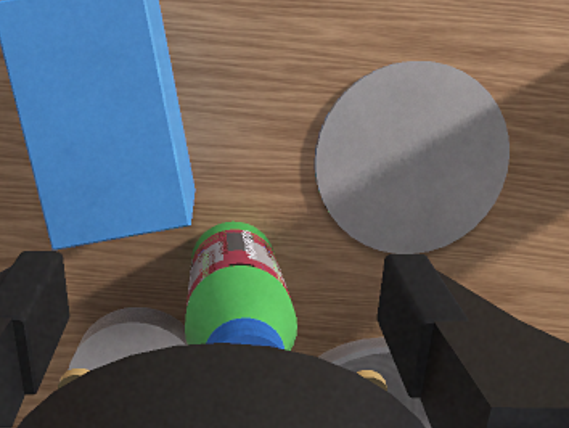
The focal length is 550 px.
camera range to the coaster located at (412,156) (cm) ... 30
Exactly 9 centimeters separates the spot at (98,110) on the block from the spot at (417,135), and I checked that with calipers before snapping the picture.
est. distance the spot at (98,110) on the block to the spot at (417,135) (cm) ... 9
